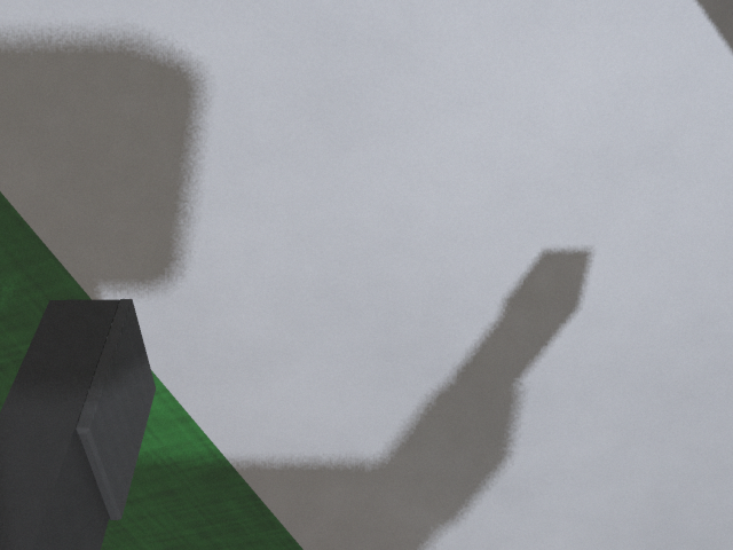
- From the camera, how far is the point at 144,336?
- 0.233 m
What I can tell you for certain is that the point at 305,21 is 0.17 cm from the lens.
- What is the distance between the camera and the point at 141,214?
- 0.204 m
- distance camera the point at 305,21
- Roughly 0.169 m. The 0.17 cm figure must have the wrong number or unit.
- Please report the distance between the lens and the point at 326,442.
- 0.264 m
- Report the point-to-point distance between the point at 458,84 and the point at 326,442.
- 0.132 m
